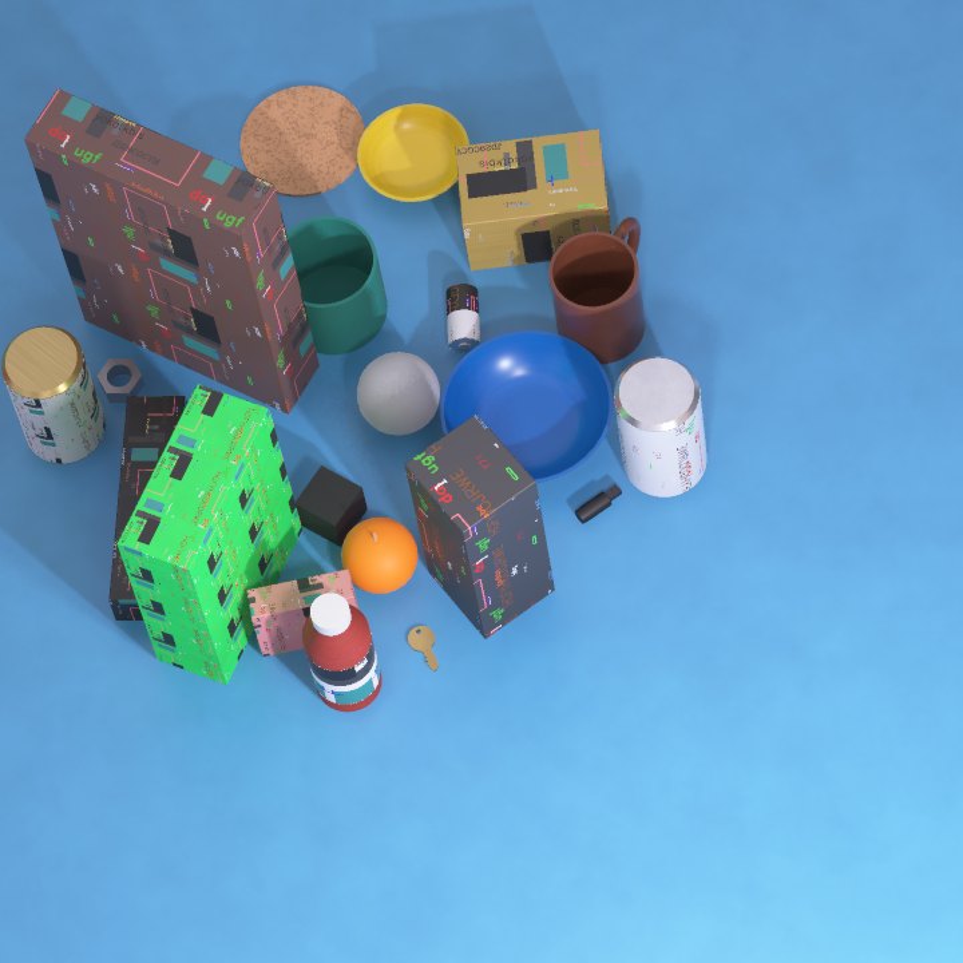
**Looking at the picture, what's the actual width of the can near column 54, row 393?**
6cm

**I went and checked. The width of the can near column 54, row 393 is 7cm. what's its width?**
7cm

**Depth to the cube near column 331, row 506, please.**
427cm

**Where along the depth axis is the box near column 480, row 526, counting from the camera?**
407cm

